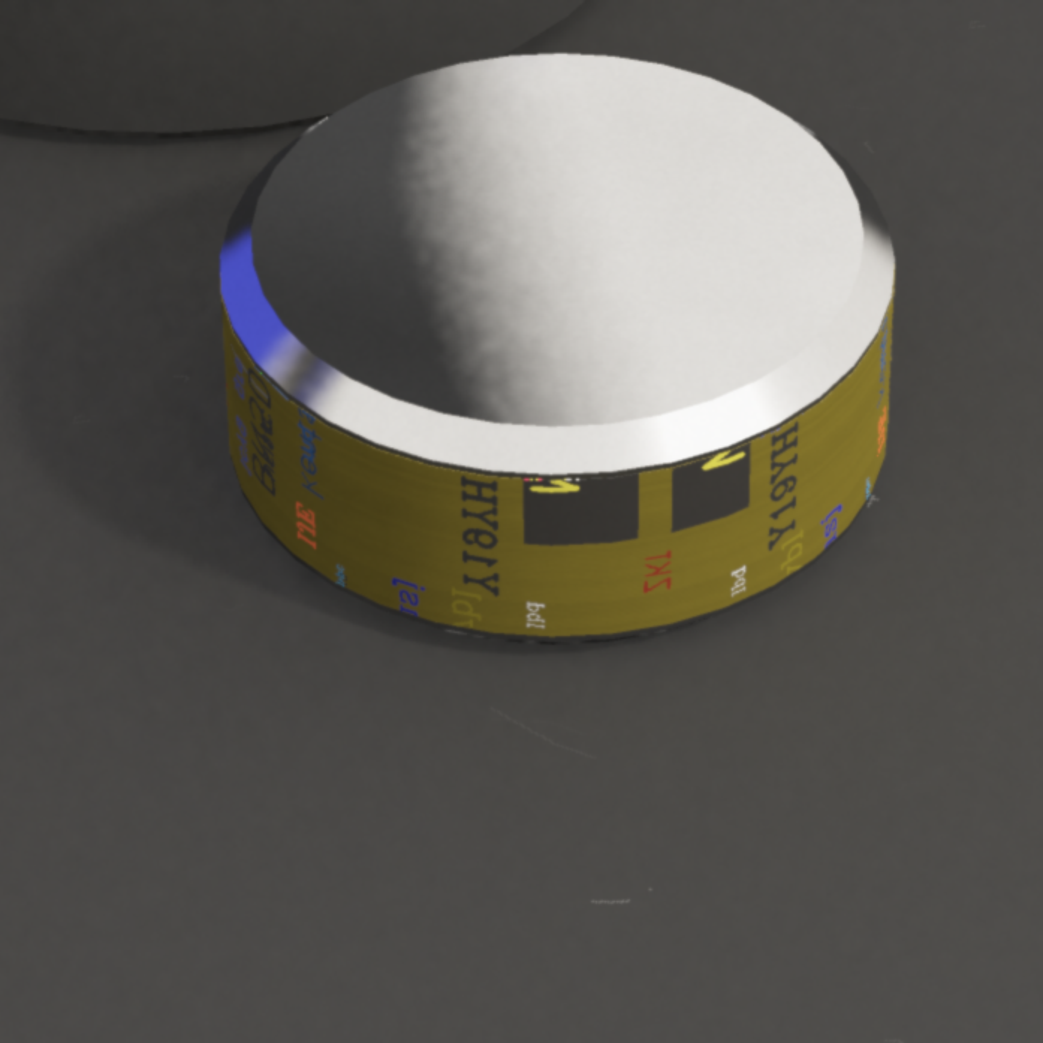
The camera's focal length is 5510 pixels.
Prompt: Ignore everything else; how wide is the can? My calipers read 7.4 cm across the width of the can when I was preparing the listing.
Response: 7.4 cm.

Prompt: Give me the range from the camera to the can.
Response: About 60.2 cm.

